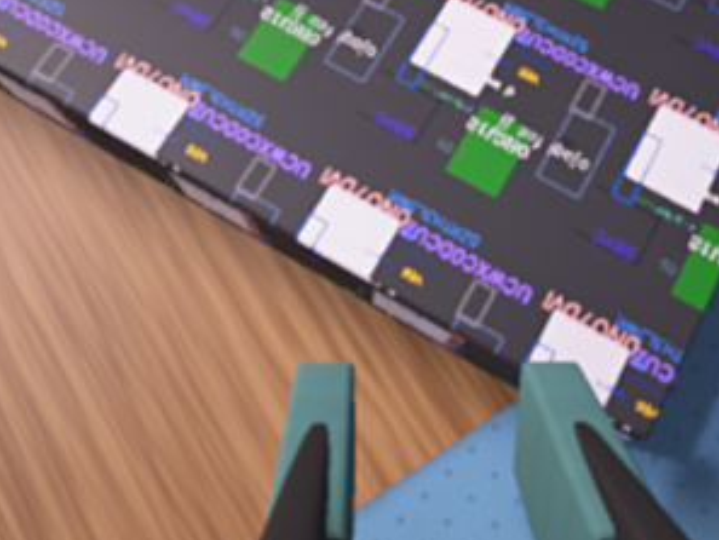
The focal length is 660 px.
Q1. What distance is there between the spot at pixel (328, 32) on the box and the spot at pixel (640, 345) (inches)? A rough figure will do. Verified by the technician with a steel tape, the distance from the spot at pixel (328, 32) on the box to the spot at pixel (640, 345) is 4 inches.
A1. 4 inches

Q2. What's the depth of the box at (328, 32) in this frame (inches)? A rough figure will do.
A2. 6 inches

